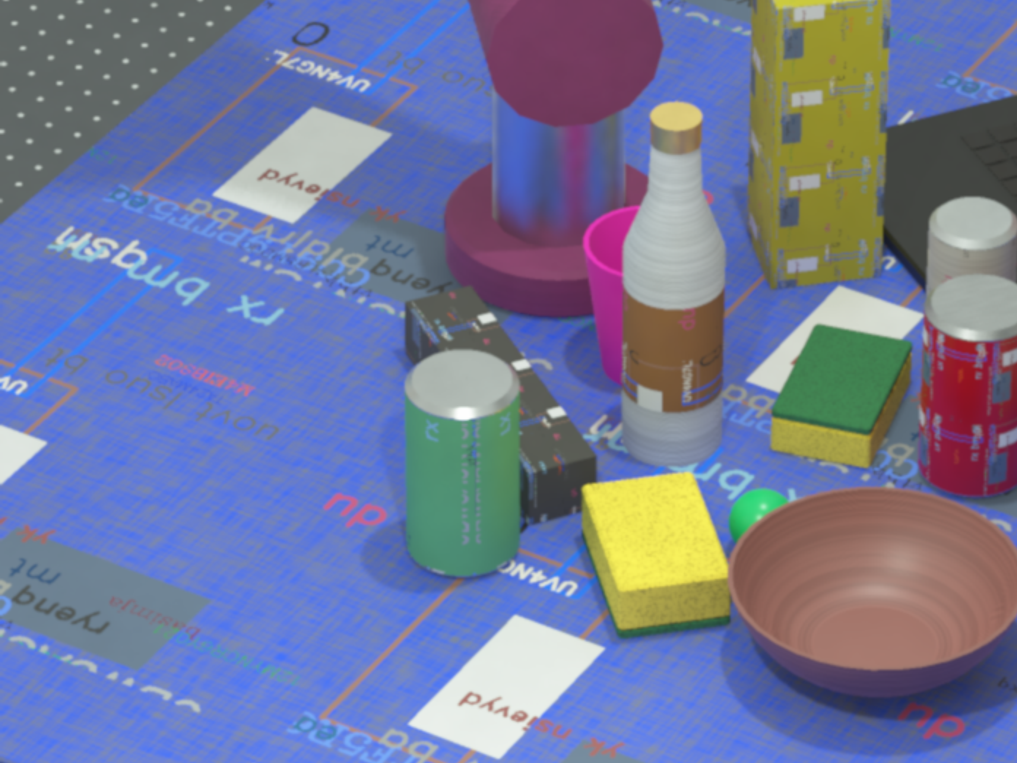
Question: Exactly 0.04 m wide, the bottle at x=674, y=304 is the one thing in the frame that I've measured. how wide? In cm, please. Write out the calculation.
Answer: Real span: about 4.0 cm (from the question)
So the width is 4.0 cm.
